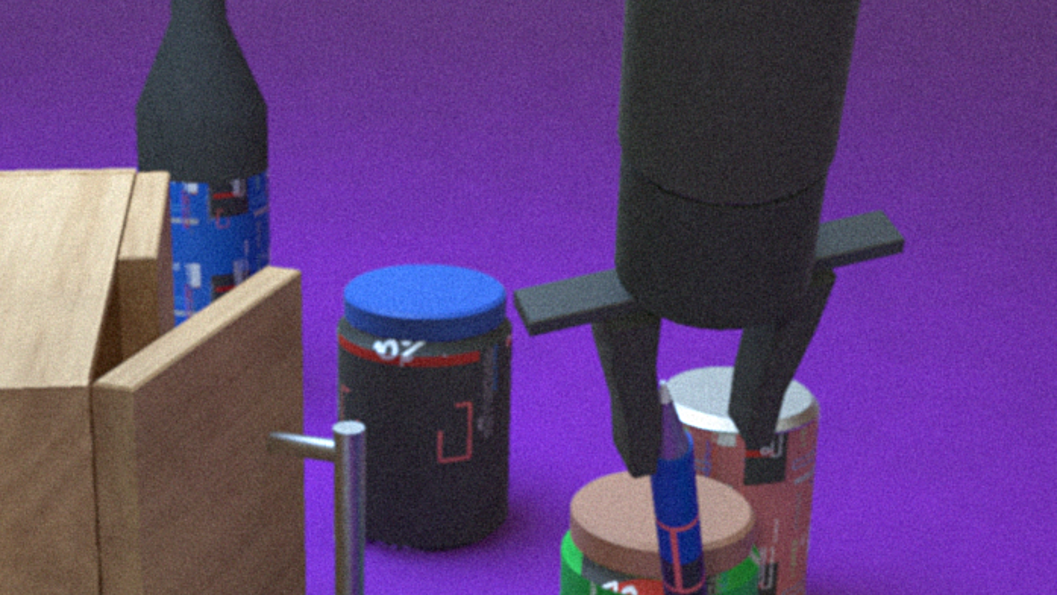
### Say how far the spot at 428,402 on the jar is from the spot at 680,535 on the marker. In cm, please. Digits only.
29.9

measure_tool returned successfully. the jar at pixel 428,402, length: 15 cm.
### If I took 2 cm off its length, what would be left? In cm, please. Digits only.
13

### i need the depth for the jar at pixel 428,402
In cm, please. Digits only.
86.4

